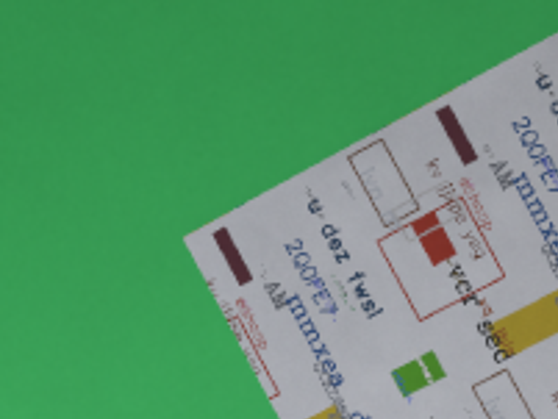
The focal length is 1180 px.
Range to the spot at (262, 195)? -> roughly 39.1 centimetres
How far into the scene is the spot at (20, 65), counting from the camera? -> roughly 40.5 centimetres
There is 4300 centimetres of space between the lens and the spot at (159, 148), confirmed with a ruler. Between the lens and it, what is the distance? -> About 39.7 centimetres, going by the photo. Is 4300 centimetres a typo?
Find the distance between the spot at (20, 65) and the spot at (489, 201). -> roughly 16.4 centimetres
